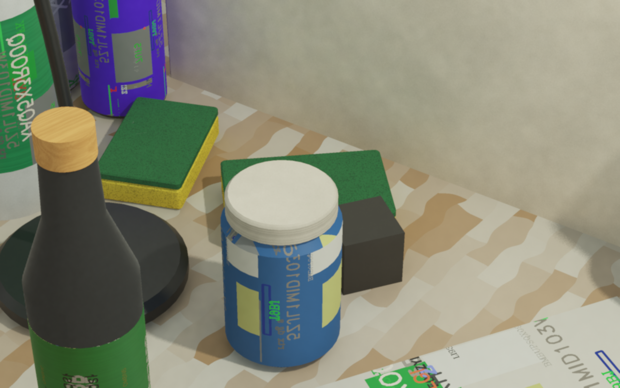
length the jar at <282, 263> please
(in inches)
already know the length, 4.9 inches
4.9 inches
